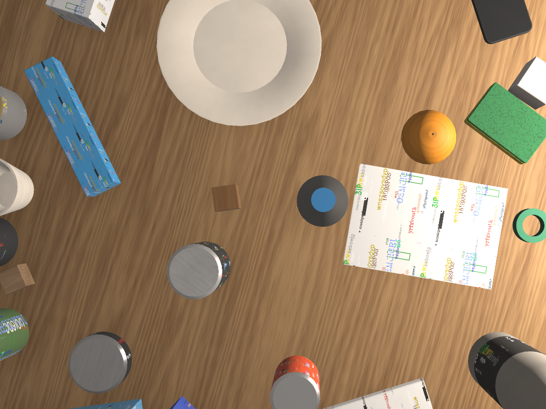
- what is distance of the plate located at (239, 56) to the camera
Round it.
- Around 42 inches.
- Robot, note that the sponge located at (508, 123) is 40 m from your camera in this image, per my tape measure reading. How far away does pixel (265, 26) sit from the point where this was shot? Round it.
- The depth is 42 inches.
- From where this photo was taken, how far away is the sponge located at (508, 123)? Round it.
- 40 m can't be right. It looks like about 40 inches.
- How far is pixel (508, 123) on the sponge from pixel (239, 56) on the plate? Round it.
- Close to 16 inches.
